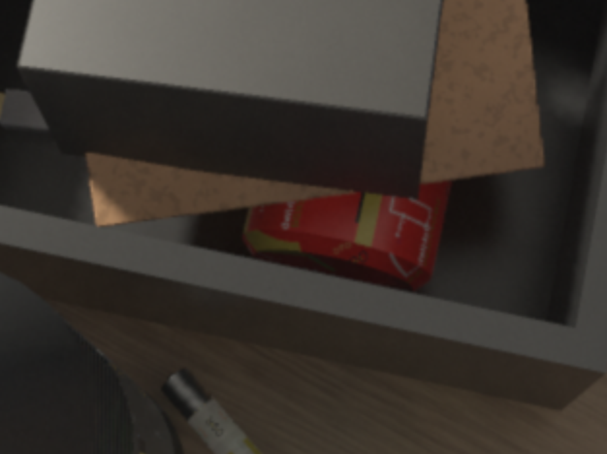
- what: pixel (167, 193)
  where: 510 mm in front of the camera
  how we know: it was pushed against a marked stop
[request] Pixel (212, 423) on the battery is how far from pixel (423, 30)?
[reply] 184 mm
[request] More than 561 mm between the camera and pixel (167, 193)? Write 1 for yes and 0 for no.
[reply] 0
